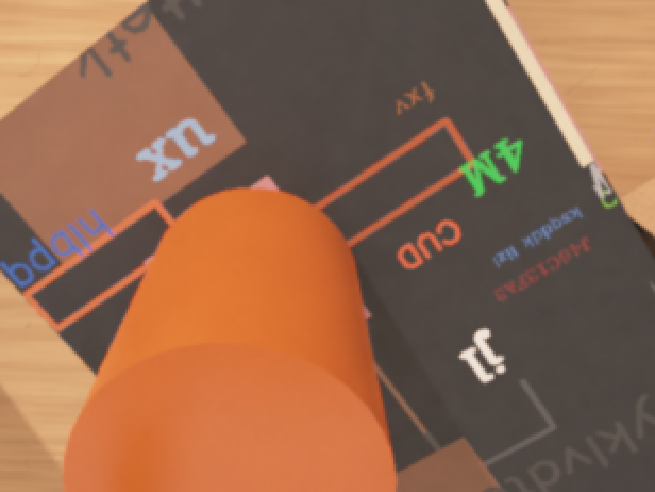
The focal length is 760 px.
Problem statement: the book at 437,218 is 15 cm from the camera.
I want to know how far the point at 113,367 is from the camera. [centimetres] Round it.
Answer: 9 cm
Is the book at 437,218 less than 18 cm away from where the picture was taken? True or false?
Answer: true
